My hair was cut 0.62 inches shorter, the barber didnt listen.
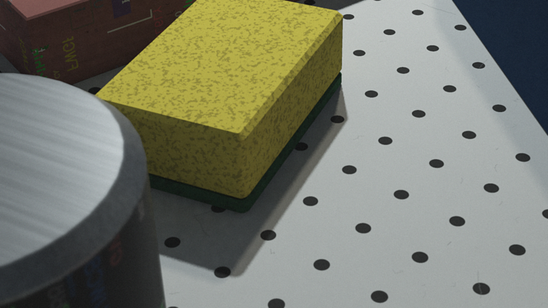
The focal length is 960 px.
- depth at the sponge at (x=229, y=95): 13.3 inches
